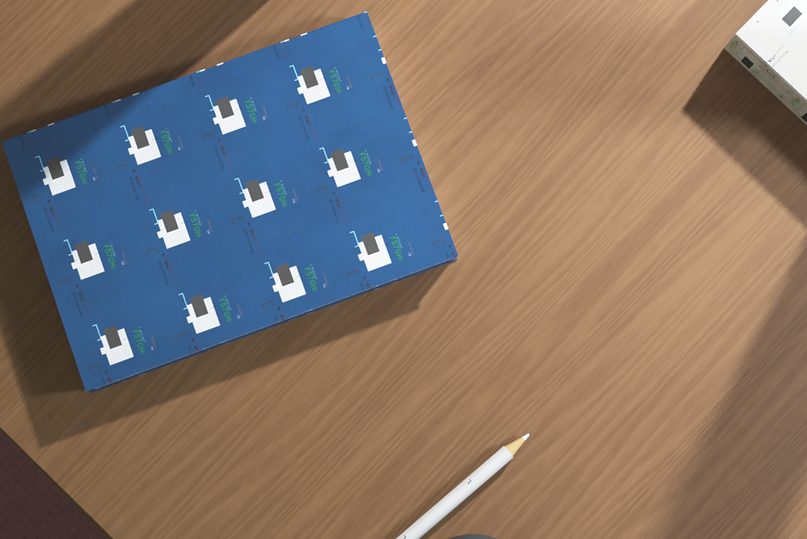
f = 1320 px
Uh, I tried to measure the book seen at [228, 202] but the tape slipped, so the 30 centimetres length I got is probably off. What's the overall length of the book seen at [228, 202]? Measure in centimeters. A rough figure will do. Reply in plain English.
The true length of the book seen at [228, 202], not its pixel size, is 24 centimetres.
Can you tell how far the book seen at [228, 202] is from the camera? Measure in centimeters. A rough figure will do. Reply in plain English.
Along the camera's viewing axis, the book seen at [228, 202] is 81 centimetres out.
